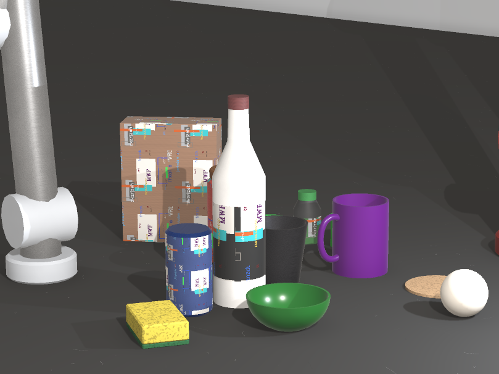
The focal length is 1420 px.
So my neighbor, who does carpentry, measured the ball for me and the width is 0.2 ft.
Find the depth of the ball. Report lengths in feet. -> 6 ft
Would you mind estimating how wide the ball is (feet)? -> 0.2 ft
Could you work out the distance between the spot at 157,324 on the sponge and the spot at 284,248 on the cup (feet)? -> 0.9 ft
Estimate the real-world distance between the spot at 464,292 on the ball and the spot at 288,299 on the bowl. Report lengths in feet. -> 0.8 ft
